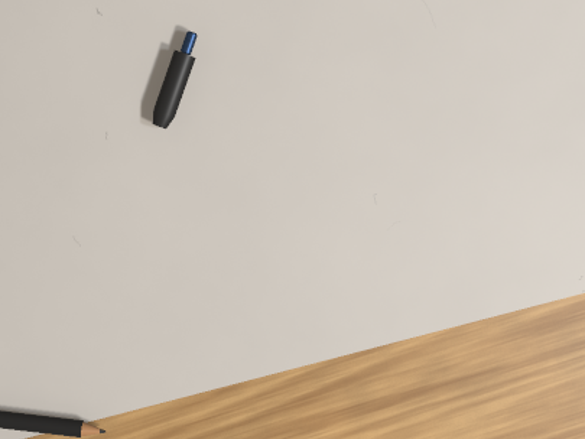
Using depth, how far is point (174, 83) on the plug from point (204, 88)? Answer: 1.9 cm.
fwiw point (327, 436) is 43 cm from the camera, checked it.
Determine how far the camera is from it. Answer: 43 cm.
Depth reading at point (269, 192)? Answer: 40.5 cm.
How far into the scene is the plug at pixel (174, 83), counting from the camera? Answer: 38 cm.
